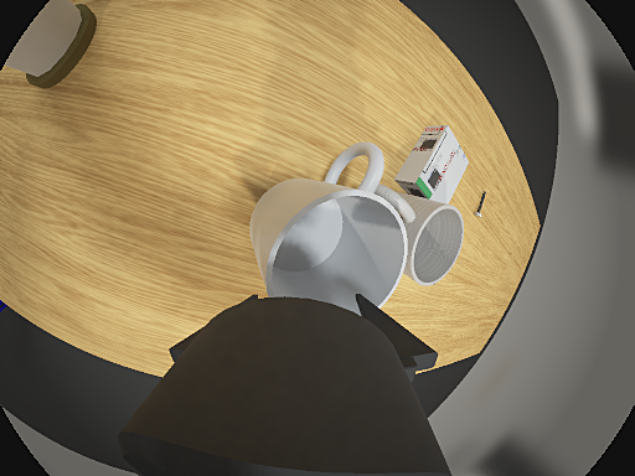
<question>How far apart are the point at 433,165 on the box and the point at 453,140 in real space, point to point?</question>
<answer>roughly 1.9 in</answer>
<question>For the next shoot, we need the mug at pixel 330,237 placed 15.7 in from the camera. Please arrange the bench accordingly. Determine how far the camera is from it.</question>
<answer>It's about 8.4 in away.</answer>
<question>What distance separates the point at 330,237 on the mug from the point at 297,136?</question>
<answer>Somewhere around 3.9 in.</answer>
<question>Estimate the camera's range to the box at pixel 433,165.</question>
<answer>Estimated at 7.8 in.</answer>
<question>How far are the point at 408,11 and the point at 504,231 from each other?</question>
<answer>~18.4 in</answer>
